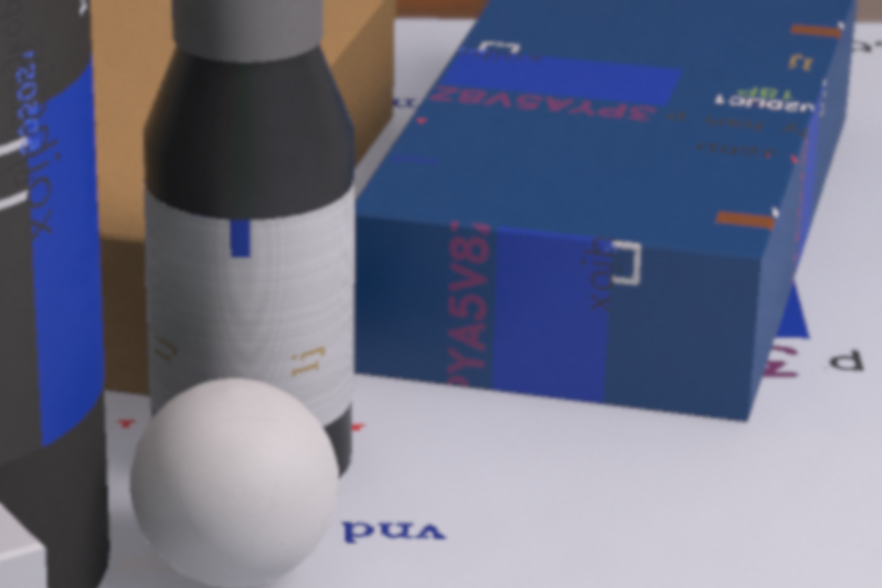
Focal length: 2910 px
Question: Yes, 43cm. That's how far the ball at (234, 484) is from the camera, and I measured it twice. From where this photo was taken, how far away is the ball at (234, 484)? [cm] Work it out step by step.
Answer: Depth ≈ 43.0 cm, as given
Answer: 43.0 cm
